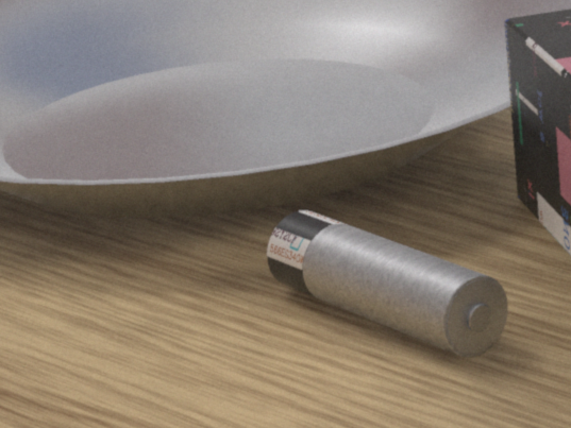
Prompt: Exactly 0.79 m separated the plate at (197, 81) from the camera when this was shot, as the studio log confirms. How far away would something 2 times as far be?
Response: 1.58 m.

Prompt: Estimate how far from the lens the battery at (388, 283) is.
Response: Approx. 0.596 m.

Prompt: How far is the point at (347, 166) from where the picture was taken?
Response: Approx. 0.665 m.

